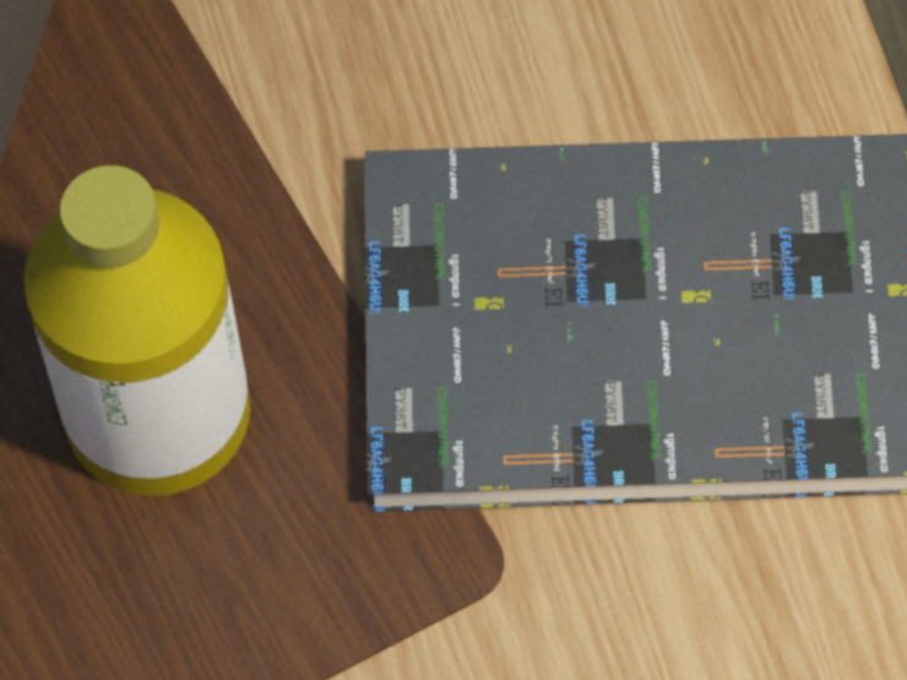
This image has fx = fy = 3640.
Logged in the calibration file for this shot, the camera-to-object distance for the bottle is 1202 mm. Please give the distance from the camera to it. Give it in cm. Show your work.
Distance = 120.2 cm (given)
Answer: 120.2 cm
